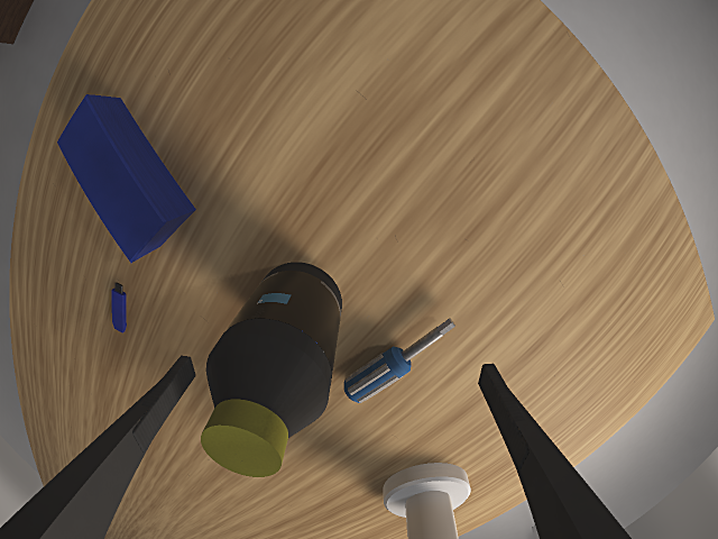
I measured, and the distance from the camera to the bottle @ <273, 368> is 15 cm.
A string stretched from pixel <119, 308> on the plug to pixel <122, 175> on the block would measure 16 cm.
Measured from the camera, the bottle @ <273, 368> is 15 cm away.
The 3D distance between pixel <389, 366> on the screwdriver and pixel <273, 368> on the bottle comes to 14 cm.
